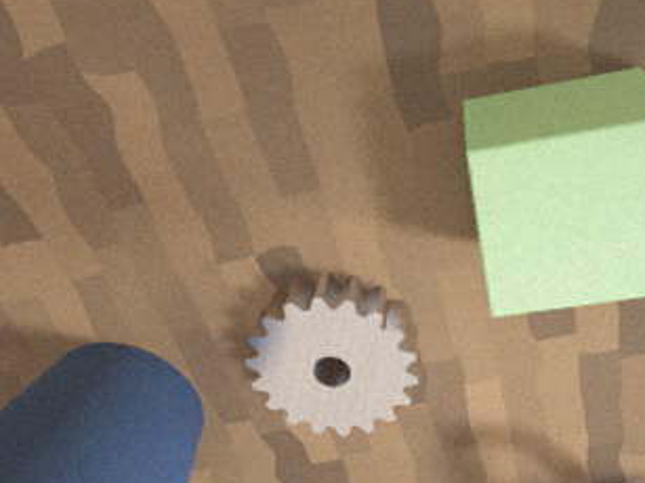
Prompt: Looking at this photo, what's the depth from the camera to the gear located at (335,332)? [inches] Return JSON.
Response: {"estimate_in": 7.5}

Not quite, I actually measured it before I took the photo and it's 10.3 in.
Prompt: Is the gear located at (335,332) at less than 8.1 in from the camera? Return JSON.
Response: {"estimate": false}

